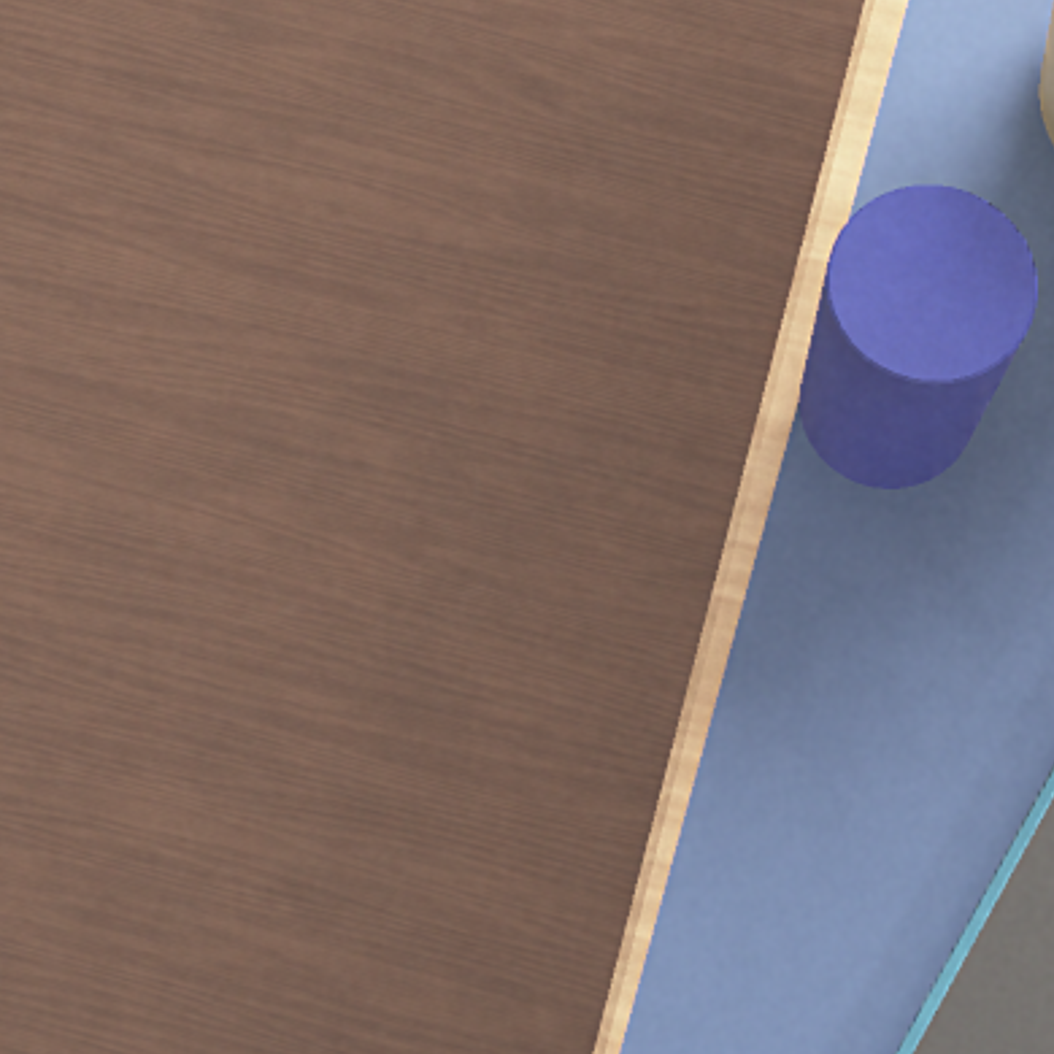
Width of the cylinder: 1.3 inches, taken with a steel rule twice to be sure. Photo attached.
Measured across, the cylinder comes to 1.3 inches.
